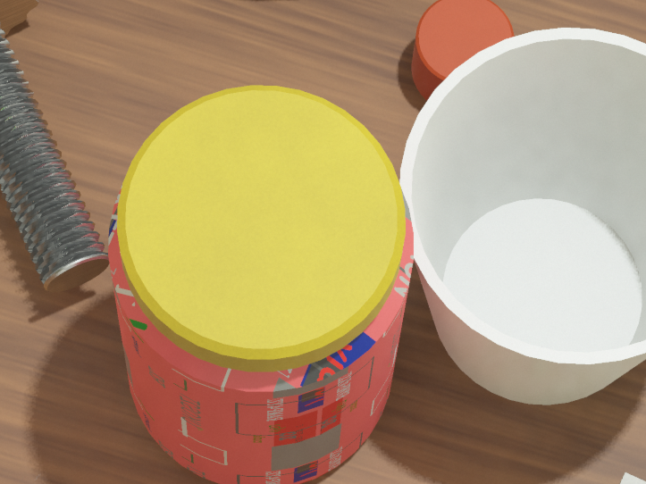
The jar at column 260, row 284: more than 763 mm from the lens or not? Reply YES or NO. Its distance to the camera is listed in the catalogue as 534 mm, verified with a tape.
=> NO
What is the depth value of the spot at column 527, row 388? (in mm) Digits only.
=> 613
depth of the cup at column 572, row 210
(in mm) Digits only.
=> 649
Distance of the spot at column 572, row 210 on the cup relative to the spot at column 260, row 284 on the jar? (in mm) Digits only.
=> 134
